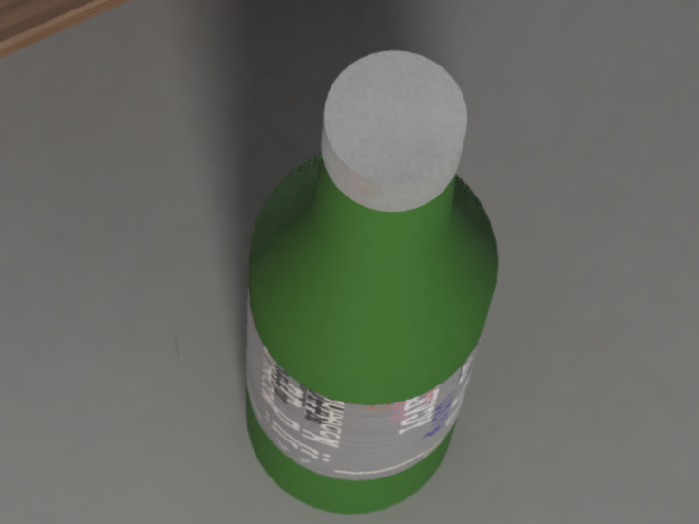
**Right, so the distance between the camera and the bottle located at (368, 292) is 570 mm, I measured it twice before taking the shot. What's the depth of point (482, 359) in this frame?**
725 mm

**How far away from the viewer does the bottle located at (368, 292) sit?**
570 mm

